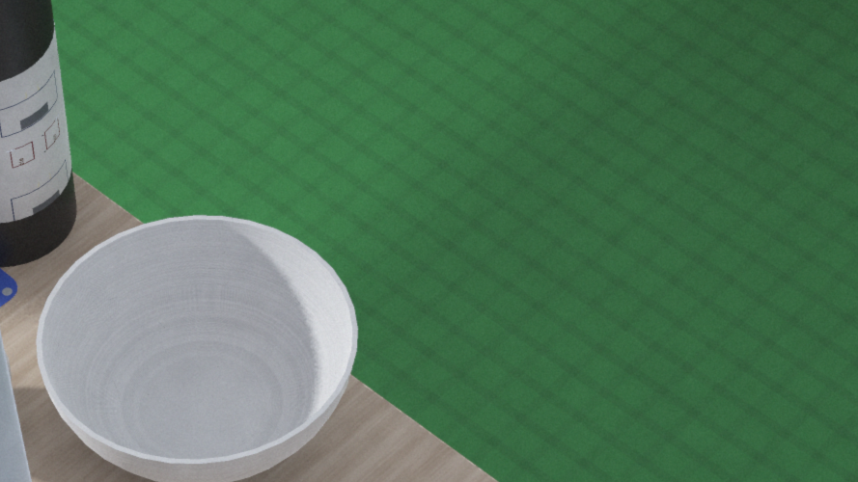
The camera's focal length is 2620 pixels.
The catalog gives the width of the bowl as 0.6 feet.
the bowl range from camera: 5.2 feet
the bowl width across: 0.6 feet
